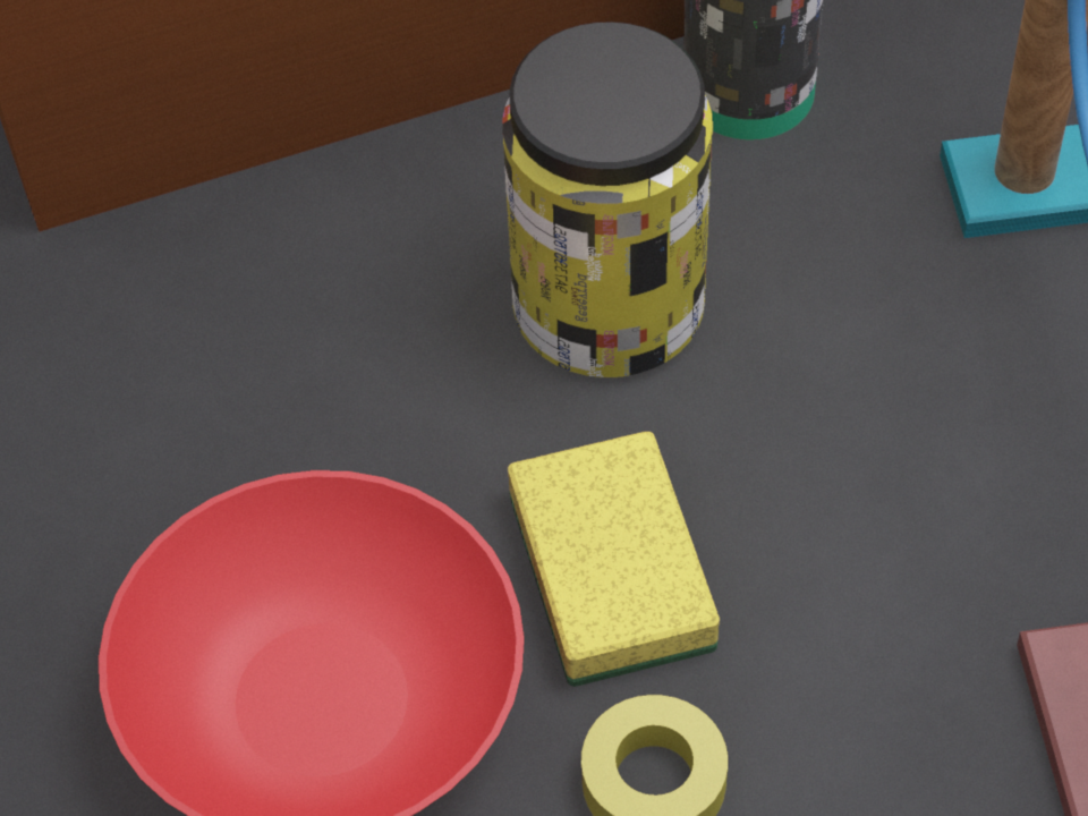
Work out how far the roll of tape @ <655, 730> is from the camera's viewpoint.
1.048 metres
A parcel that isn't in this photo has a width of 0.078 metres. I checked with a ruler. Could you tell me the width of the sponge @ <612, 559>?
0.069 metres
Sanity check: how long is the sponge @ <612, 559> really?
0.105 metres
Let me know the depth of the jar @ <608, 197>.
1.058 metres
